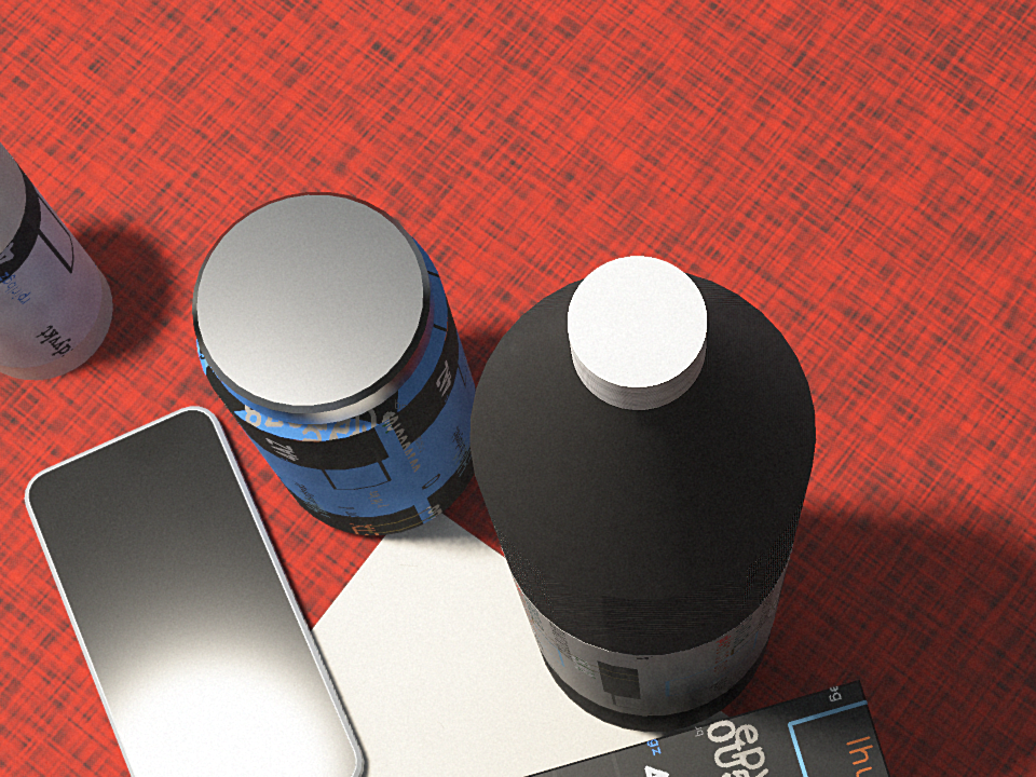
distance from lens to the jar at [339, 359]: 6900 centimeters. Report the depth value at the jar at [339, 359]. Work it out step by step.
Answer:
6900 centimeters can't be right, so I'll go by the picture.
Real span ~ 7.6 cm
Edge pixels: (247, 434), (443, 289)
Apparent span = sqrt((443 - 247)**2 + (434 - 289)**2) = 244 px
Focal length ~ 1890 px
Depth = focal length * real span / apparent span = 1890 * 7.6 / 244 = 58.9 cm
